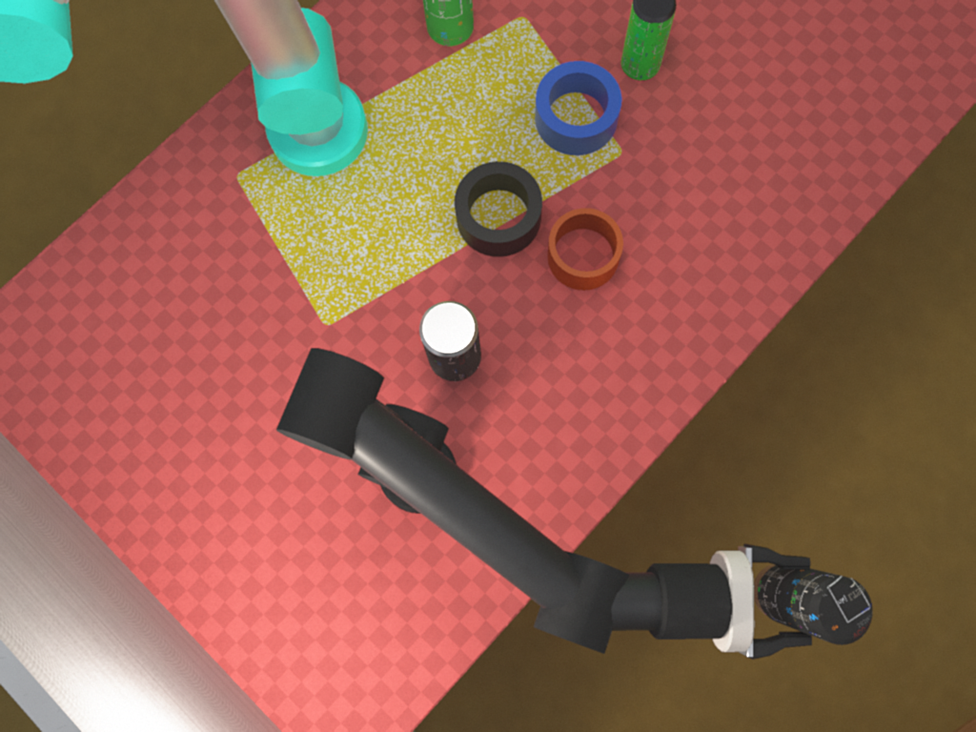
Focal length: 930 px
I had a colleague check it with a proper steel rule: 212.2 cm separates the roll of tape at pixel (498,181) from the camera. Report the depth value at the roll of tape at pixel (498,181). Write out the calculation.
Distance = 212.2 cm, as given
Answer: 212.2 cm
